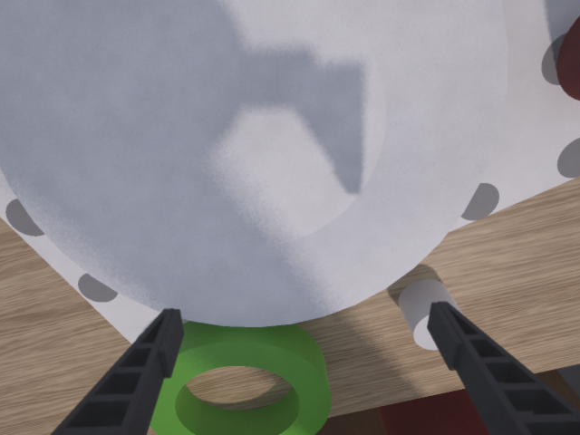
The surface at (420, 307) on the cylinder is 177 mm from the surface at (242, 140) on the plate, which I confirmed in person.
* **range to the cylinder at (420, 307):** 281 mm
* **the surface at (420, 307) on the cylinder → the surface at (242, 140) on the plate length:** 177 mm
